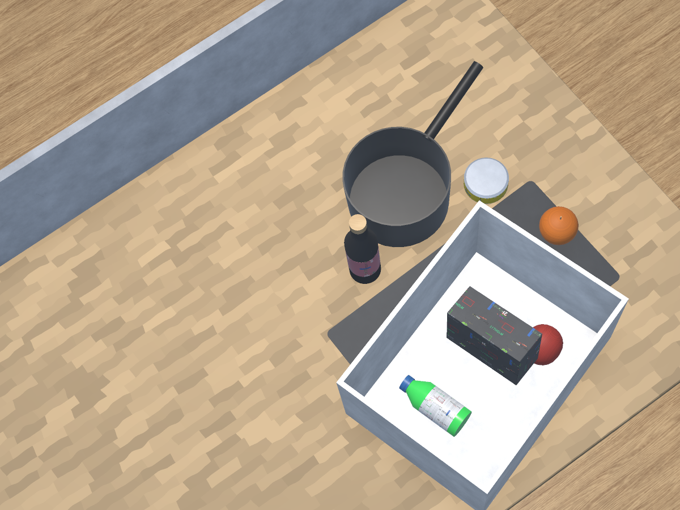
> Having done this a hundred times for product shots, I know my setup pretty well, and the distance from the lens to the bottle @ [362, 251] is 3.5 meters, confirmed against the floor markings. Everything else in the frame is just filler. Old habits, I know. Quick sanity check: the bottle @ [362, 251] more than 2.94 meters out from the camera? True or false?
true
